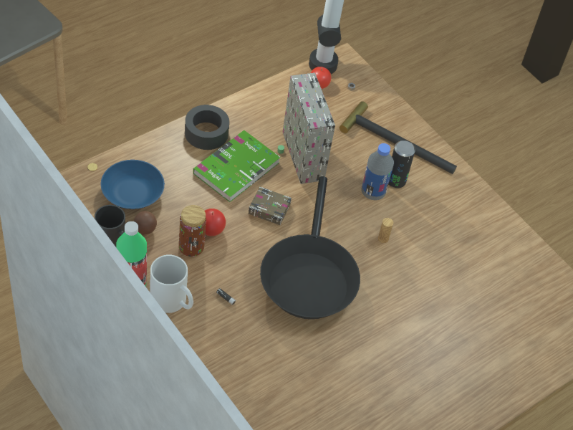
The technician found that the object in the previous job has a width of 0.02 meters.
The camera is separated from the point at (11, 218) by 2.88 meters.
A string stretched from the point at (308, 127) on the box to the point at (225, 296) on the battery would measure 0.46 meters.
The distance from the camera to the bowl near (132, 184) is 2.96 meters.
